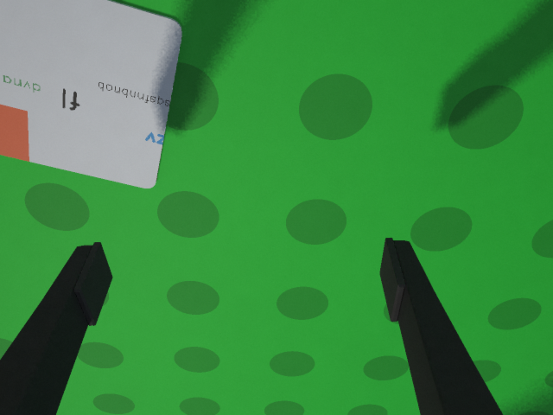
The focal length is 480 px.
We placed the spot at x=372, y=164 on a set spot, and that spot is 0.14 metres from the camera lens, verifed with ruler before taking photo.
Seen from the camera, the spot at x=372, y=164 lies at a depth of 0.14 metres.
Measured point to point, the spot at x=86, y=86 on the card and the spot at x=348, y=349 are 0.14 metres apart.
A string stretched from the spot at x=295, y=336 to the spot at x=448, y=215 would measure 0.08 metres.
